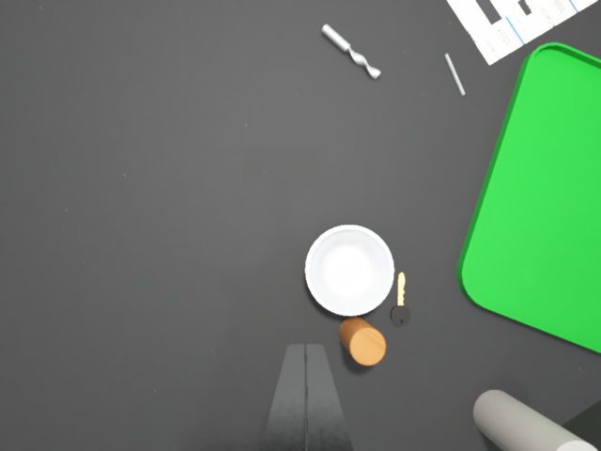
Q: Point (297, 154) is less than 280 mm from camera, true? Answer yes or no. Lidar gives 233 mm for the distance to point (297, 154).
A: Yes
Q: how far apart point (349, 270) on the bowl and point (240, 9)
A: 208 mm
